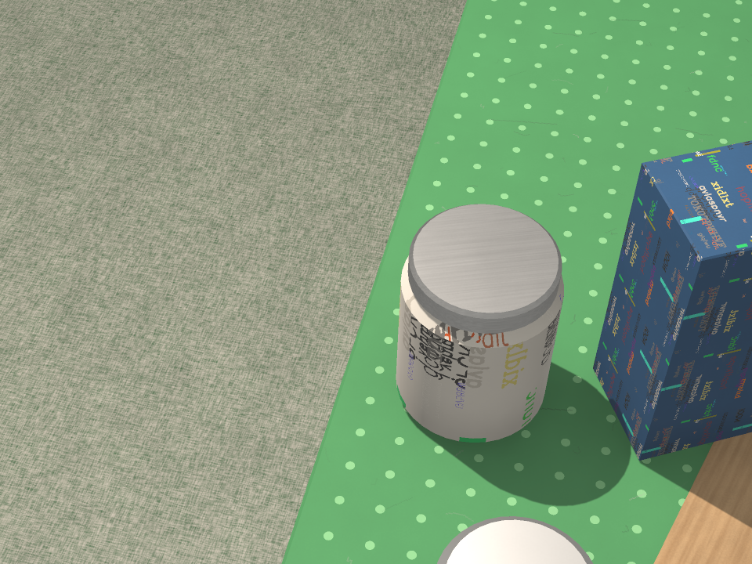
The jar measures 7.8 centimetres across.
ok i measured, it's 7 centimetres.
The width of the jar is 7 centimetres.
